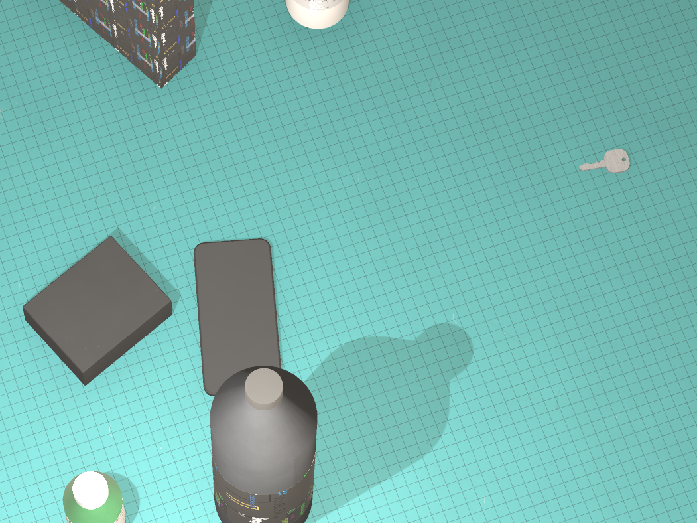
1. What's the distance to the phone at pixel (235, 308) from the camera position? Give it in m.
approximately 2.59 meters
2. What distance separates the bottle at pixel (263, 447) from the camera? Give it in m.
approximately 2.28 meters
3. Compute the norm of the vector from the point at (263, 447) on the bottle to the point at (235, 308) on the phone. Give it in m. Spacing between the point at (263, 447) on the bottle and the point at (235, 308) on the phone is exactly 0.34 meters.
0.34 meters
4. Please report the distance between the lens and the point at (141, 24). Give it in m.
approximately 2.71 meters
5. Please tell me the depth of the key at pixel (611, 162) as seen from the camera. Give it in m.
approximately 2.8 meters
